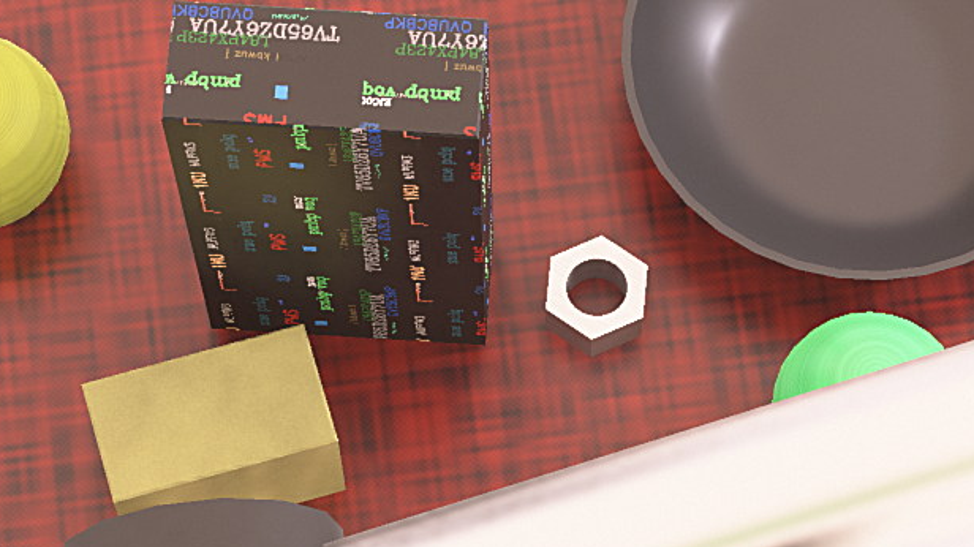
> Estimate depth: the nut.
115.5cm
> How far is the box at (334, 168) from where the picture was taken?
102.6cm
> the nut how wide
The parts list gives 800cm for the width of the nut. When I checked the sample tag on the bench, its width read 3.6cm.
That 800cm doesn't fit this picture. I'd estimate 3.1cm.
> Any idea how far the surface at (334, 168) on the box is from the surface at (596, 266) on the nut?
15.4cm
